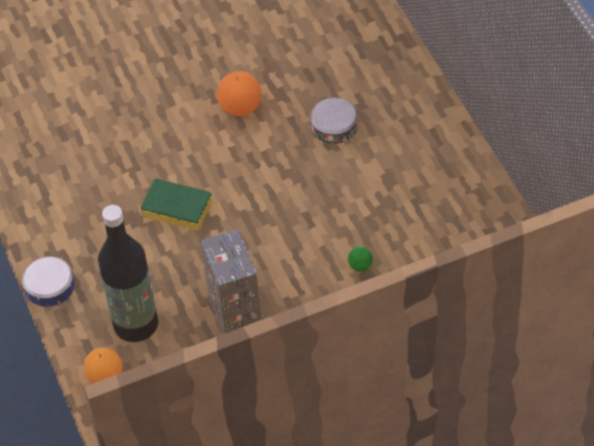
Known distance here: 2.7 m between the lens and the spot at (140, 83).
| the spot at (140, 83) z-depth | 2.7 m. |
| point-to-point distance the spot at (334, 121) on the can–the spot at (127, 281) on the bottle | 0.43 m. |
